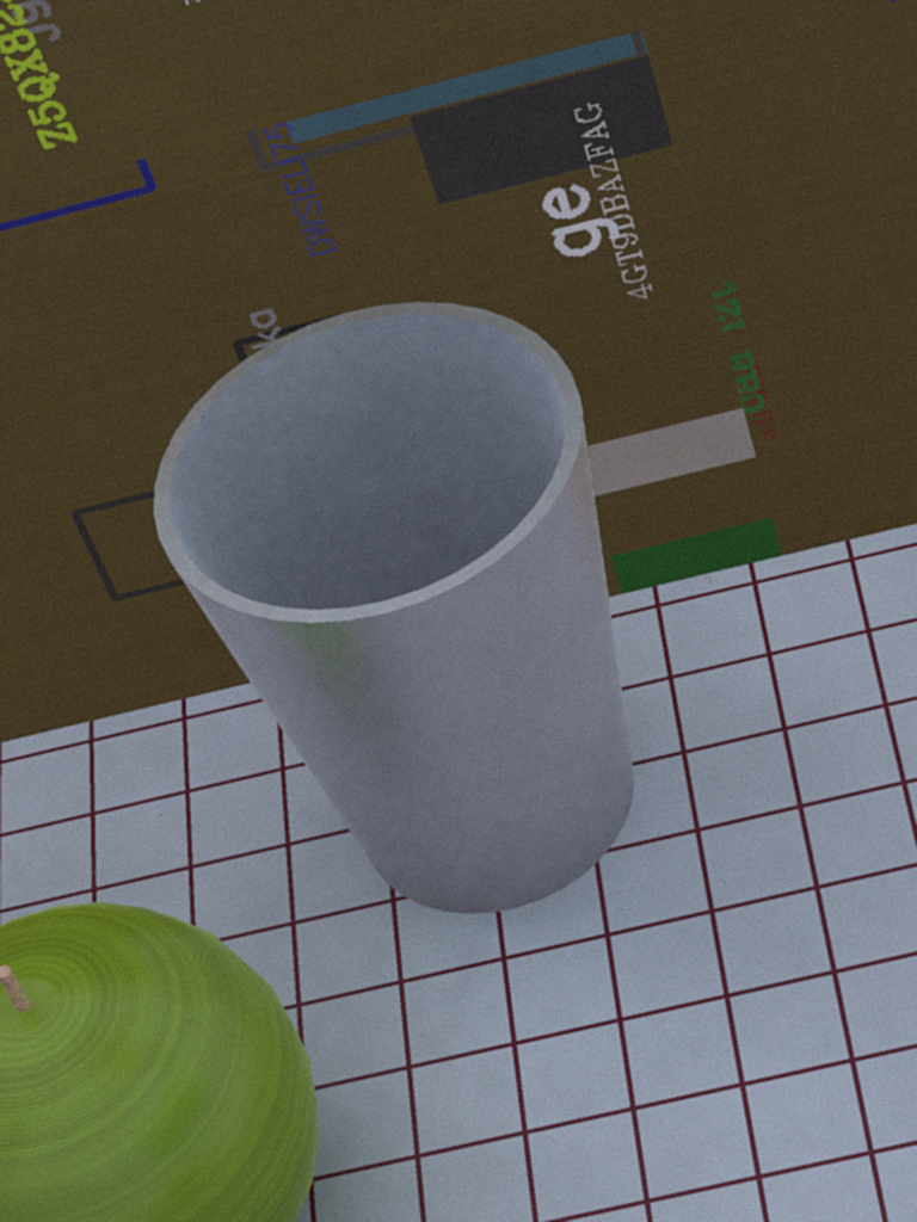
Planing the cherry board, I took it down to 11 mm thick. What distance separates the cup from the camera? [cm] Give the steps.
Real span ≈ 7.3 cm
Edges: (270, 712), (594, 498)
Span in the image = sqrt((594 - 270)^2 + (712 - 498)^2) = 388 px
Focal length ≈ 3500 px
Distance = focal length * real span / span in the image = 3500 * 7.3 / 388 = 65.9 cm
